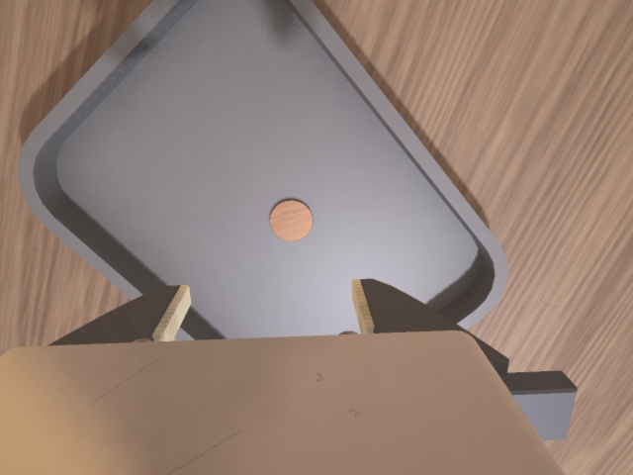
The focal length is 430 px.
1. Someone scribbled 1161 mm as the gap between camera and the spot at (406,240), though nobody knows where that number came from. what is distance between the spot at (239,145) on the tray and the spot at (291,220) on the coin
roughly 48 mm
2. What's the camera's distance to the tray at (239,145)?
roughly 223 mm
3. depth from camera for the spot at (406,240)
roughly 244 mm
